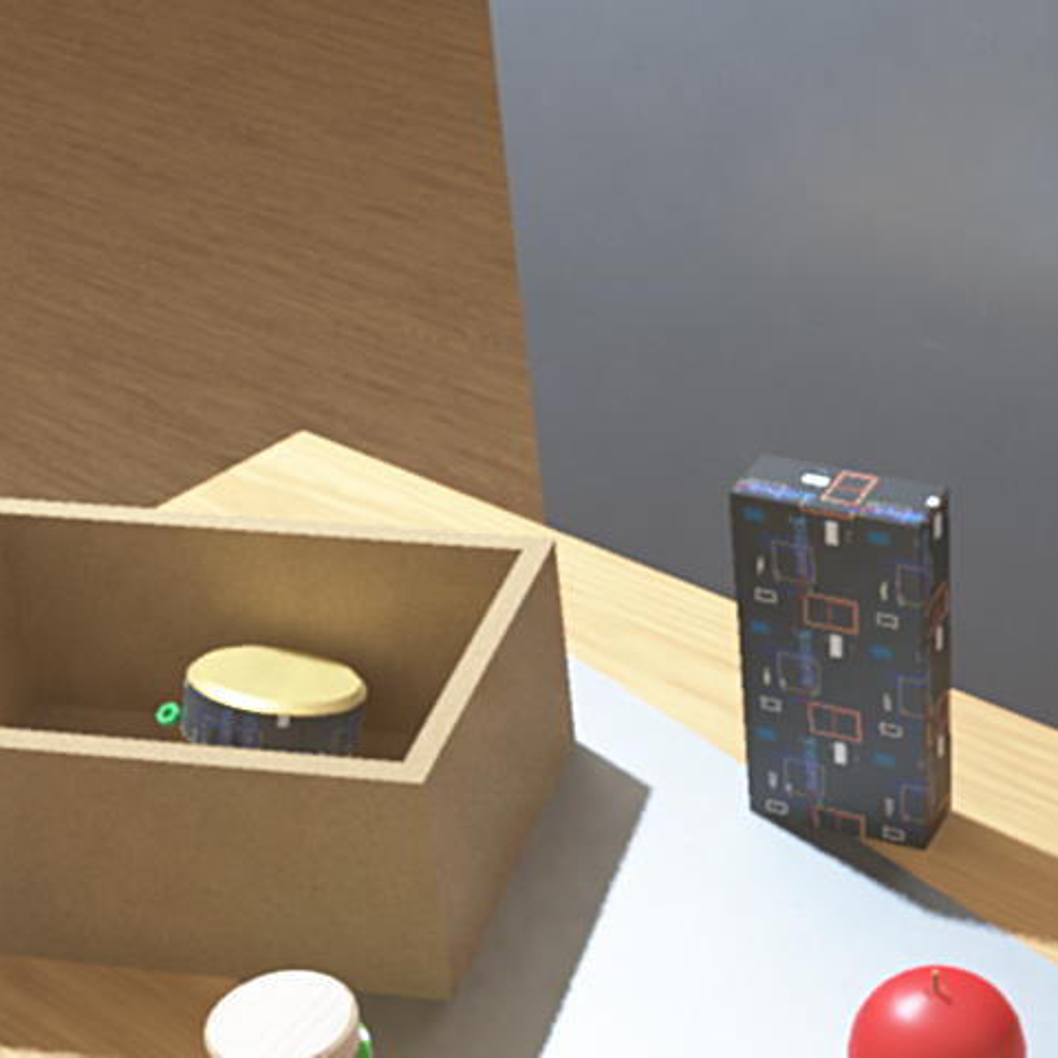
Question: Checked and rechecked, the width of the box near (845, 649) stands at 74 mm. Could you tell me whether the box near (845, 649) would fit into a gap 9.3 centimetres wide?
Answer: yes

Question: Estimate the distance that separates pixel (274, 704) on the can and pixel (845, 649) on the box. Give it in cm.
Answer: 20.2 centimetres

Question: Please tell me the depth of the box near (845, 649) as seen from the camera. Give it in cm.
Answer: 85 centimetres

